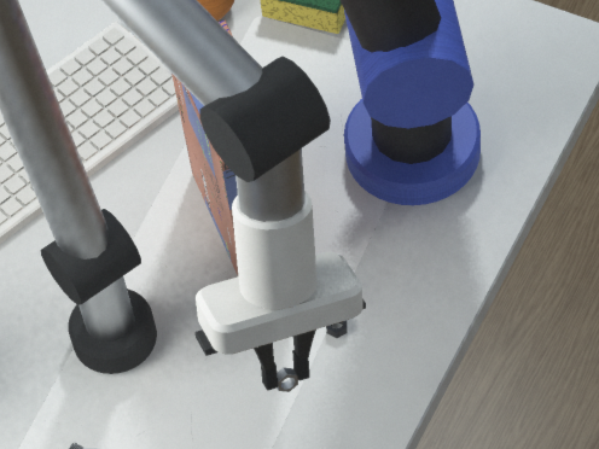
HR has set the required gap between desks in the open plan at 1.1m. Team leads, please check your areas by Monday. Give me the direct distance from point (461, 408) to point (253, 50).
They're about 0.68m apart.
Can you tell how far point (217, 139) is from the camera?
It's roughly 1.36m from the lens.
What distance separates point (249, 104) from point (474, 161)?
~0.67m
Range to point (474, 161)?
Close to 1.97m.
